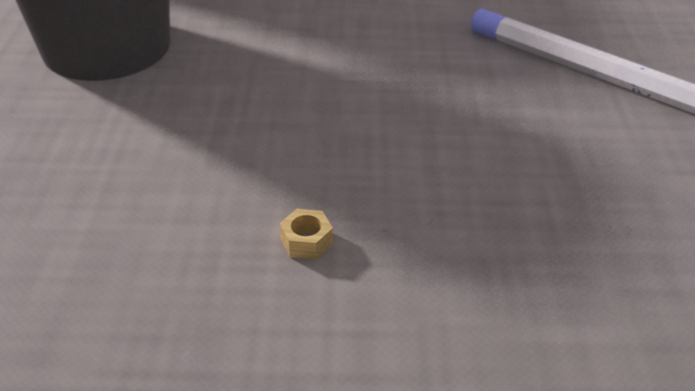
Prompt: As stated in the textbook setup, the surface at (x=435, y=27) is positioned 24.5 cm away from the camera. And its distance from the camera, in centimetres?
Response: 24.5 cm

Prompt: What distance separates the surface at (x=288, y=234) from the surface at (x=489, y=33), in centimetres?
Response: Around 10.7 cm

